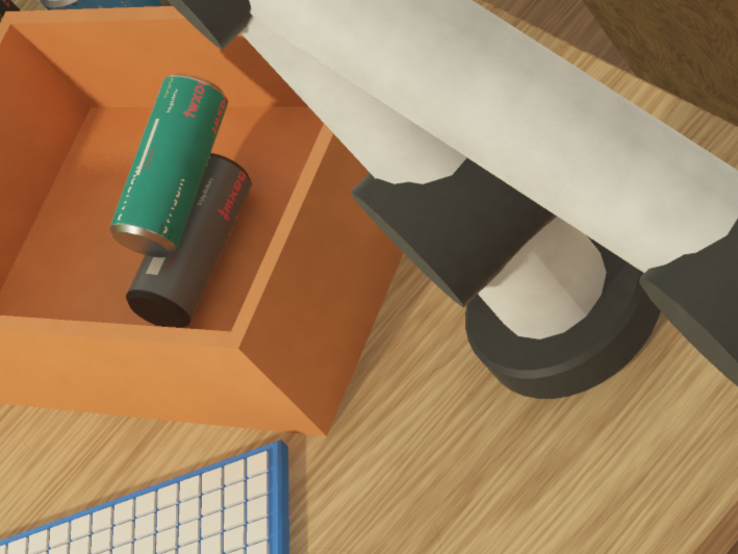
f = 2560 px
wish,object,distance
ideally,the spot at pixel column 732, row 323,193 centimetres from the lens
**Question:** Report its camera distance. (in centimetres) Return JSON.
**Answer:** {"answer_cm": 147}

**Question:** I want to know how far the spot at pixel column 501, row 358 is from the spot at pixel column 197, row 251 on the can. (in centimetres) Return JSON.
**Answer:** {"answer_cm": 31}

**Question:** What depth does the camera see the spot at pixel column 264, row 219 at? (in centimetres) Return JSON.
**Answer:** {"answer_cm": 199}

